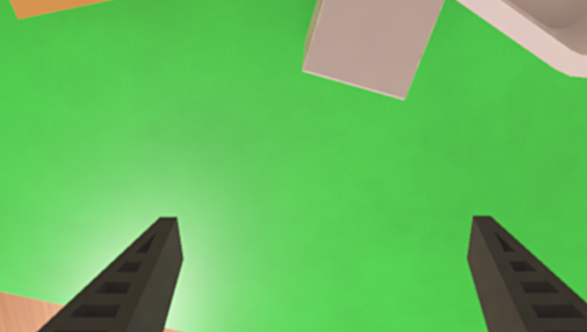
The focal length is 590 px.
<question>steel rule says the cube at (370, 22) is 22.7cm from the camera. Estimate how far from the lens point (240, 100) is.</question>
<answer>29.4cm</answer>
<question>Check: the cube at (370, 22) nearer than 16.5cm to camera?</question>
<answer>no</answer>
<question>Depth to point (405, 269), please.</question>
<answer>34.2cm</answer>
